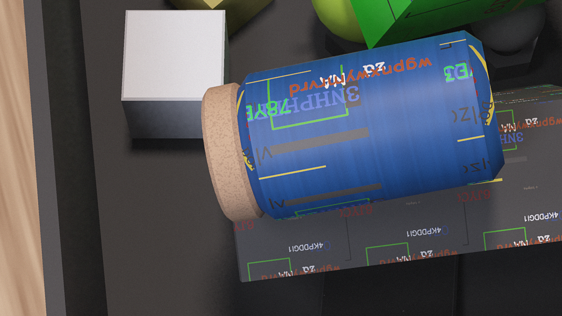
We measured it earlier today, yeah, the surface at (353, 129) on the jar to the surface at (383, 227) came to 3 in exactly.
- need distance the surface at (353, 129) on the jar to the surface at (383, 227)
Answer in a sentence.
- You said it's 3 in.
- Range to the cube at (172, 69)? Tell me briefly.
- 25 in.
